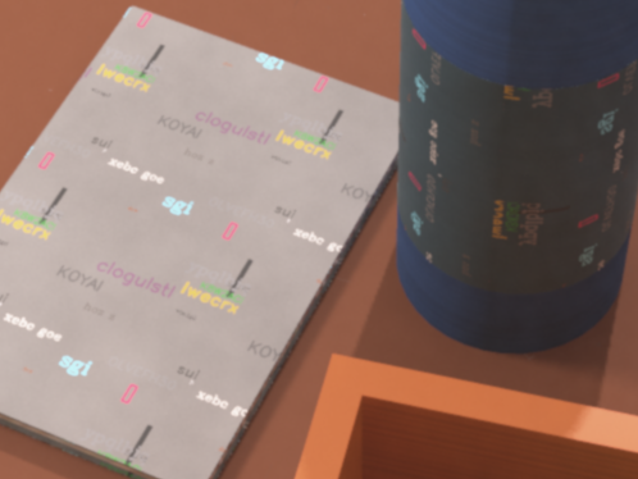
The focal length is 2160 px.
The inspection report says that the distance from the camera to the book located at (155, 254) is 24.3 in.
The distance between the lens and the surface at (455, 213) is 22 in.
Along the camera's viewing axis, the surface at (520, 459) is 19.6 in out.
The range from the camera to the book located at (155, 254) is 24.3 in.
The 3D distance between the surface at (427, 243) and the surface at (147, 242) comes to 3.4 in.
